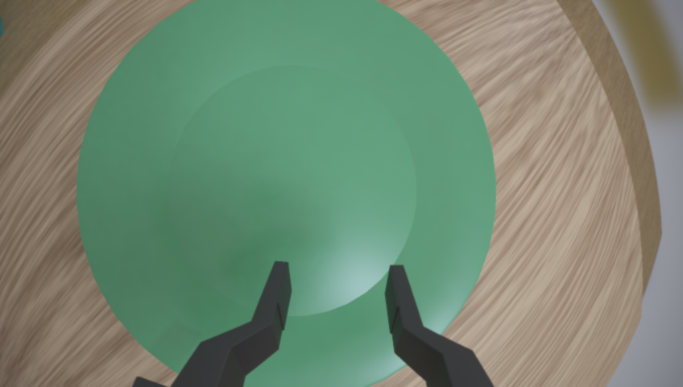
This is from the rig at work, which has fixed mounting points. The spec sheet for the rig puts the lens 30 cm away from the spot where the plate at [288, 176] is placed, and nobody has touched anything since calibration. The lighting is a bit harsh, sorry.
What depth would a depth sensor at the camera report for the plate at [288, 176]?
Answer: 30 cm
